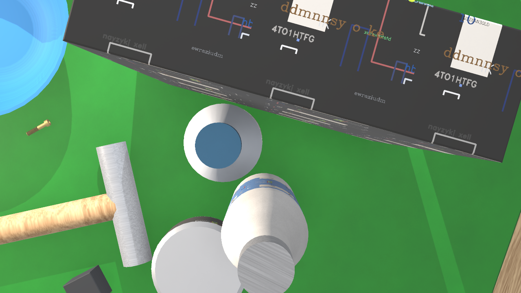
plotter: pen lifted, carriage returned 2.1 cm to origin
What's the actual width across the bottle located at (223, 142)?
5.6 cm.
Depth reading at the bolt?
51.7 cm.
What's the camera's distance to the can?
49.2 cm.
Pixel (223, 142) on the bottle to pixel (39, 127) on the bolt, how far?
23.4 cm.
